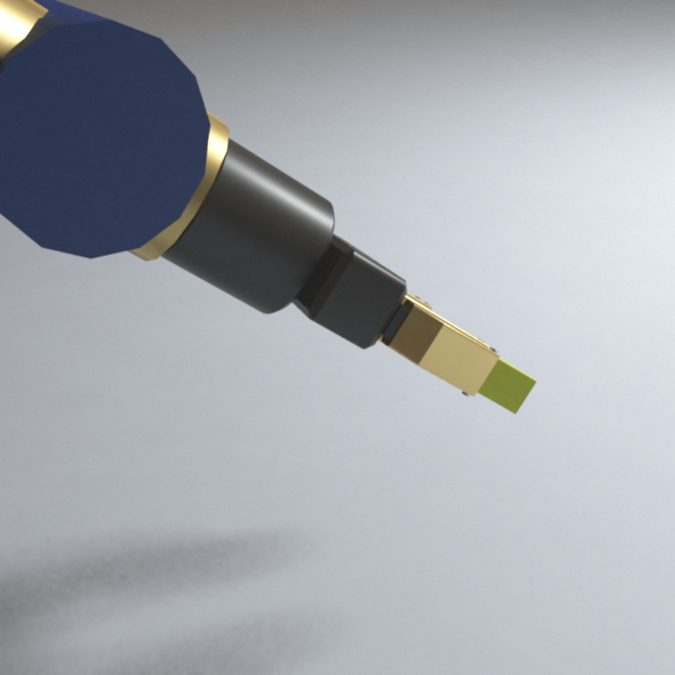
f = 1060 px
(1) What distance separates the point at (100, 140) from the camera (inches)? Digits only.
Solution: 18.3
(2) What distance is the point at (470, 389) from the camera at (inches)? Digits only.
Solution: 22
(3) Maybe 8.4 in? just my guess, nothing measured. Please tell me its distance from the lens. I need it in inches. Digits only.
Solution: 22
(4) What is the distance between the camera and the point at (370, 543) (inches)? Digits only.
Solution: 26.2
